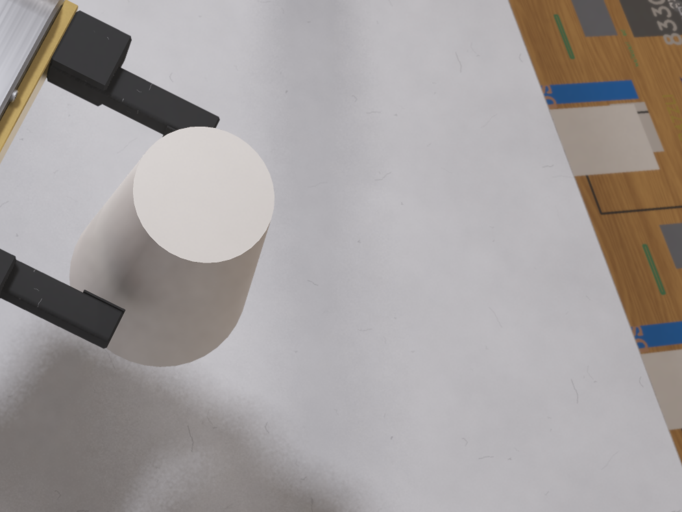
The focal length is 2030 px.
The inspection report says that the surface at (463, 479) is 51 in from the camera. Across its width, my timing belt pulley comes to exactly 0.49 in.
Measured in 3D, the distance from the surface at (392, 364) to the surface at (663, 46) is 57.8 in.
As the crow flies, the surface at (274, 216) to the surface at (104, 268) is 15.6 in.
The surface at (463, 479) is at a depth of 51 in.
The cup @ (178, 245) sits 35.7 in from the camera.
